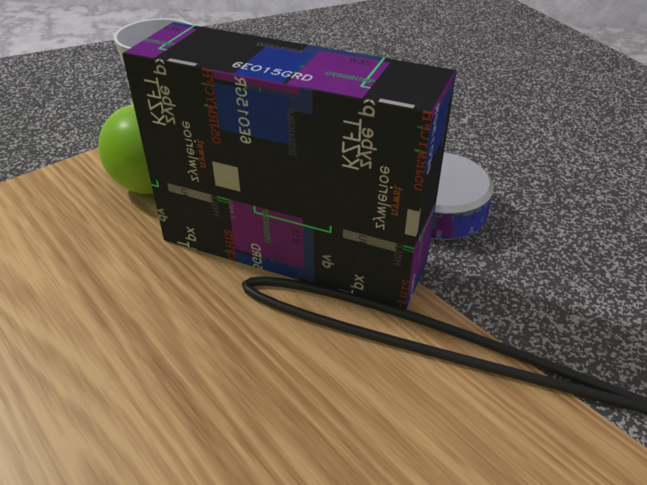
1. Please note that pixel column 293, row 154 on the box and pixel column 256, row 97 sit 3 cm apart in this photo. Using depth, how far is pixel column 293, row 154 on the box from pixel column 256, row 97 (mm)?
30 mm.
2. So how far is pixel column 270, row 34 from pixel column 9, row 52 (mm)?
1631 mm.
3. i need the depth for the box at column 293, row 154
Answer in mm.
272 mm.
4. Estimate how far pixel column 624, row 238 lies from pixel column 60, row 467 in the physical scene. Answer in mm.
316 mm.
